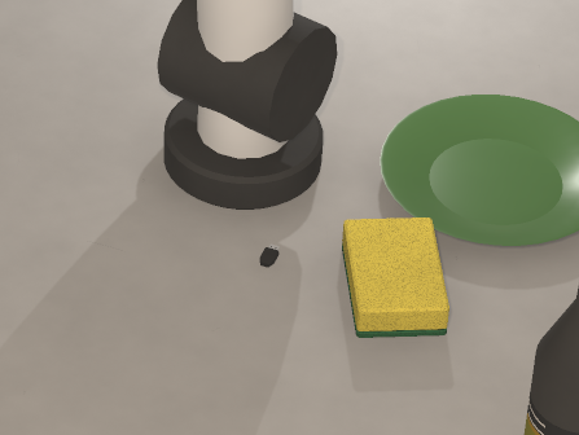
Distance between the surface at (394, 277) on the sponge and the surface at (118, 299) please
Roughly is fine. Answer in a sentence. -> It's about 0.2 m.
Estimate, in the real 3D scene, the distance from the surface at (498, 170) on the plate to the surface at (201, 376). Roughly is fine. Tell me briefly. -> Around 0.4 m, point to point.
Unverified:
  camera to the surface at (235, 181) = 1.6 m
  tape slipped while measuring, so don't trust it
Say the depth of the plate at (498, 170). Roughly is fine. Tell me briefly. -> Depth: 2.6 m.
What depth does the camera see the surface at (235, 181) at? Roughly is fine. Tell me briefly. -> 2.5 m from the camera.
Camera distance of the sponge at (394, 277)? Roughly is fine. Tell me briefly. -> Maybe 2.5 m.
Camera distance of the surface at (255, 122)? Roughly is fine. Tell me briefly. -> 2.5 m or so.
